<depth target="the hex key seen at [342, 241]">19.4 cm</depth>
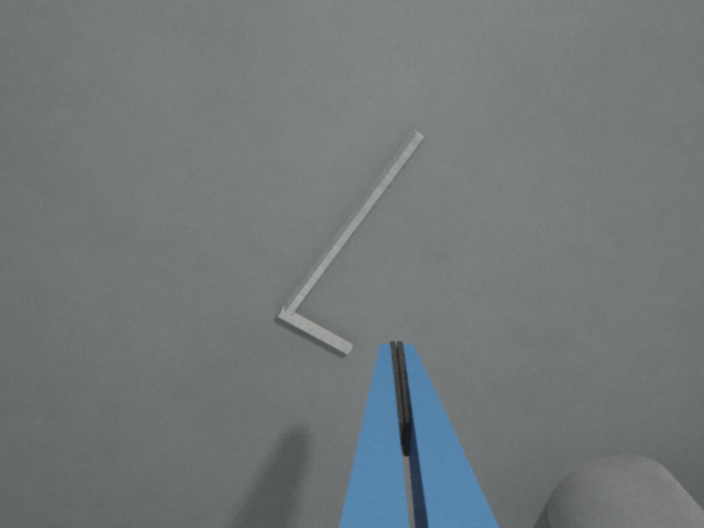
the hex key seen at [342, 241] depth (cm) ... 19.4
